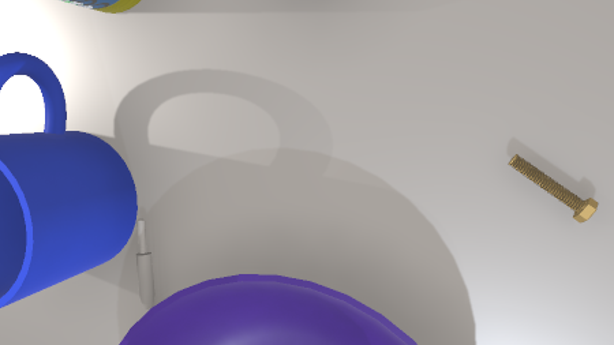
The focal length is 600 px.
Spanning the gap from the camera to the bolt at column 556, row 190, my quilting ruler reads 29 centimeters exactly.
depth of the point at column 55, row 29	35.5 centimeters.
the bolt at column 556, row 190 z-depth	29 centimeters.
